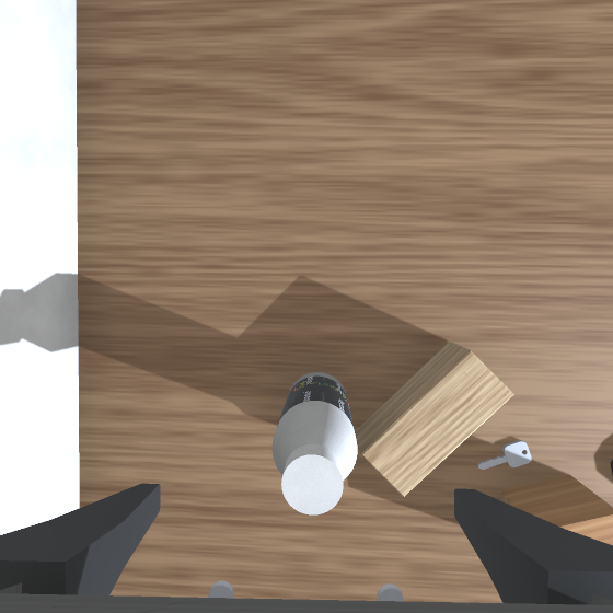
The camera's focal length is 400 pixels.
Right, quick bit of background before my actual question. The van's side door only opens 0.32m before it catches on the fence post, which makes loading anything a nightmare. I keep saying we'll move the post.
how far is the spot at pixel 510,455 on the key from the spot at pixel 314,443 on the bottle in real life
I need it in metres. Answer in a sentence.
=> Measured point to point, the spot at pixel 314,443 on the bottle and the spot at pixel 510,455 on the key are 0.205 meters apart.
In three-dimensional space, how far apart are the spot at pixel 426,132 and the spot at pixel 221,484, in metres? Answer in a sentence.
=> Taking depth into account, the spot at pixel 426,132 and the spot at pixel 221,484 are 0.337 meters apart.
